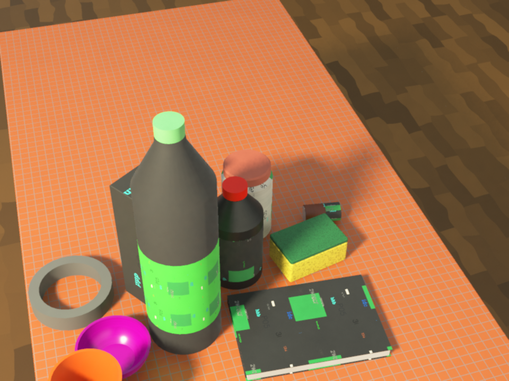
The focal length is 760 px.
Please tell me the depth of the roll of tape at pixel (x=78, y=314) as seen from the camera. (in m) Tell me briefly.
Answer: About 0.91m.
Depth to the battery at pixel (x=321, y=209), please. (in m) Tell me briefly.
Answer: Depth: 1.05m.
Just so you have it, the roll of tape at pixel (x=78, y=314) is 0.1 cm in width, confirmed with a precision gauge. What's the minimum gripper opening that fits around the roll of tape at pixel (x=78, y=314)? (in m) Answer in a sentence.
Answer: That 0.1 cm doesn't fit this picture. I'd estimate 0.1m.
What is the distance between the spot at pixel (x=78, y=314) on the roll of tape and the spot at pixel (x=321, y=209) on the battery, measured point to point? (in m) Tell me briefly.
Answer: Straight line: 0.35m.
